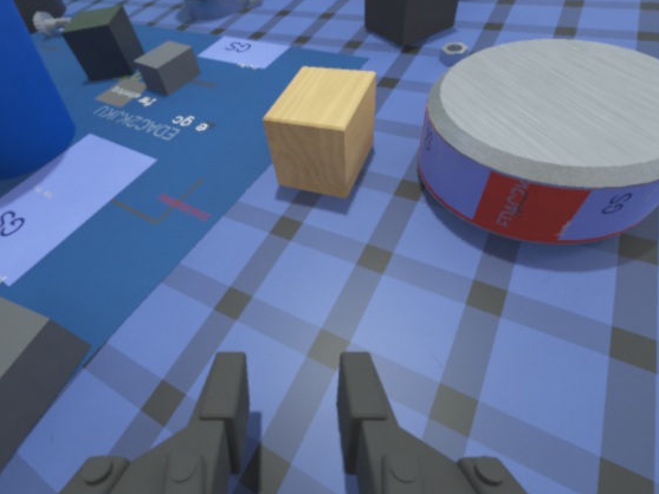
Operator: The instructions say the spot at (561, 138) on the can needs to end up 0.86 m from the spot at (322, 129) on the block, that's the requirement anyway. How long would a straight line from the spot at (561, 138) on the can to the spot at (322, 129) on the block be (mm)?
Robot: My estimate is 75 millimetres.
